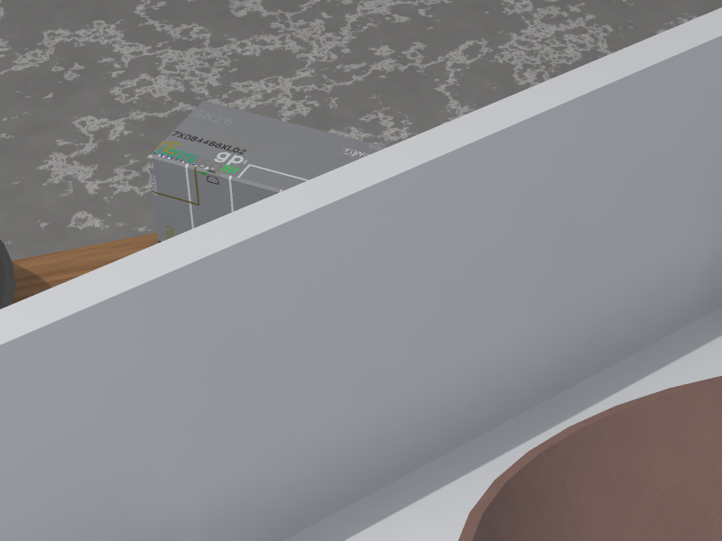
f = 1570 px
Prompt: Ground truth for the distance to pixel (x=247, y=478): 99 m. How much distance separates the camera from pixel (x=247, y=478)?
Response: It looks closer to 0.446 m, so I'd double-check that 99 m.

